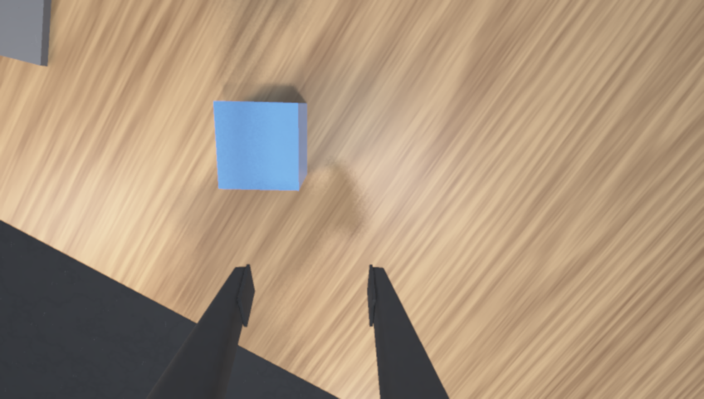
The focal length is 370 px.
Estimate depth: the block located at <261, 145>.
about 20 centimetres
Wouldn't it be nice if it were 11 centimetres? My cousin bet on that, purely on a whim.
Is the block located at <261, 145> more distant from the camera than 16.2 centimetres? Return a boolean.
true
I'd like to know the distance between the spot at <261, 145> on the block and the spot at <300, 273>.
about 11.2 centimetres
